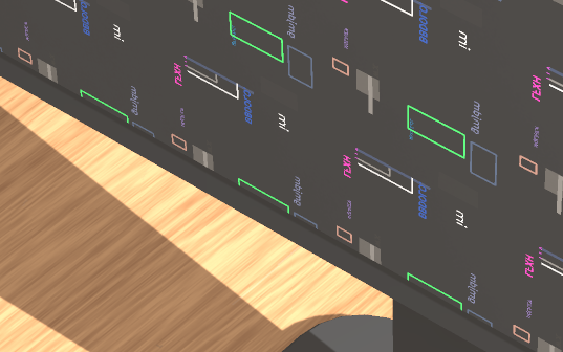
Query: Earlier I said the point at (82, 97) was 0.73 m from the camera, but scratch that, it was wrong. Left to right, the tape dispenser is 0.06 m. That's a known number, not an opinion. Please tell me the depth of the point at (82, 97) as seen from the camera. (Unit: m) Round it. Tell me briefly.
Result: Measured from the camera, the point at (82, 97) is 0.81 m away.
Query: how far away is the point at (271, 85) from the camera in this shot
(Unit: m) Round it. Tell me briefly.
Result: Measured from the camera, the point at (271, 85) is 0.75 m away.
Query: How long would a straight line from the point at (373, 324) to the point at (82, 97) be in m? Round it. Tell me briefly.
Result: The distance from the point at (373, 324) to the point at (82, 97) is 0.16 m.
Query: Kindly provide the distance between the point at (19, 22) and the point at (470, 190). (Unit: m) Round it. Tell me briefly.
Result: A string stretched from the point at (19, 22) to the point at (470, 190) would measure 0.16 m.
